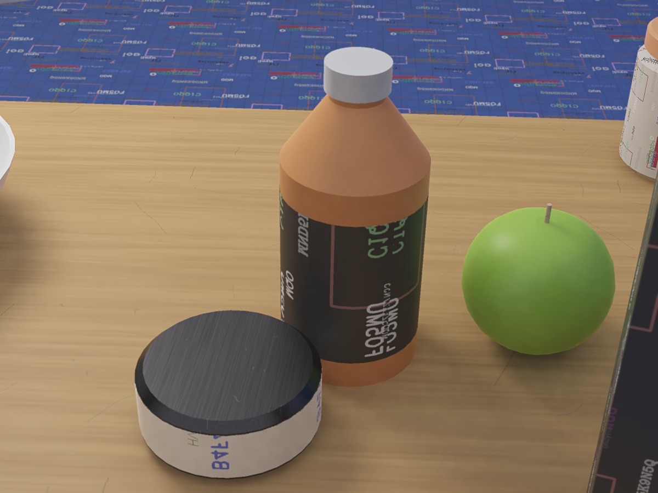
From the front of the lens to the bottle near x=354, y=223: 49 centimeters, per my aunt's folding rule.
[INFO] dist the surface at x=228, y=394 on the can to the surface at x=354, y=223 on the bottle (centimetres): 10
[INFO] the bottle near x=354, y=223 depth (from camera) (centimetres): 49
